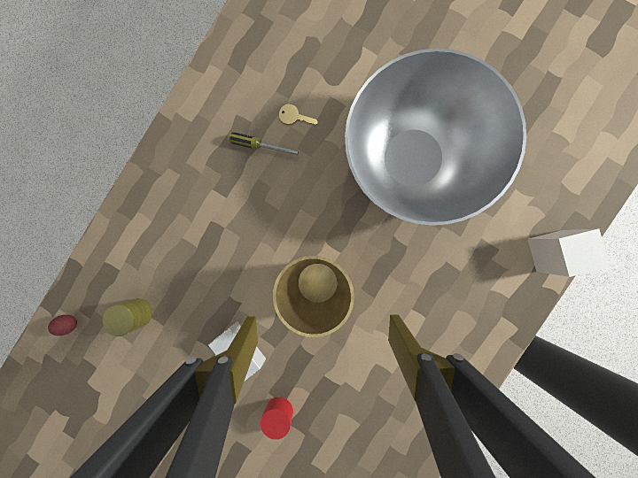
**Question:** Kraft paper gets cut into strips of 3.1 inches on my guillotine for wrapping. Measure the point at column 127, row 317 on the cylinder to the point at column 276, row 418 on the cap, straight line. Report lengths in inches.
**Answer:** Approximately 8.5 inches.

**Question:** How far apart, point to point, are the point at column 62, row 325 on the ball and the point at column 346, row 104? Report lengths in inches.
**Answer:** Approximately 17.9 inches.

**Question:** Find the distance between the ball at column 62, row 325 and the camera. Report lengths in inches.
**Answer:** Approximately 12.1 inches.

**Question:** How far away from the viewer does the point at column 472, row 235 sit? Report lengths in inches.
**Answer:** Approximately 11.9 inches.

